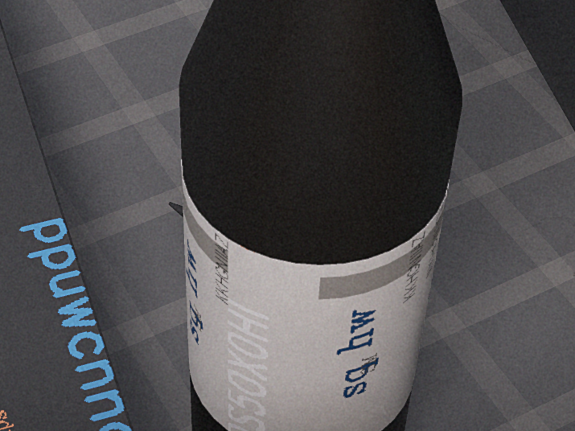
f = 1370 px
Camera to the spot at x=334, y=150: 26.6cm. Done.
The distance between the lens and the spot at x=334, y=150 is 26.6cm.
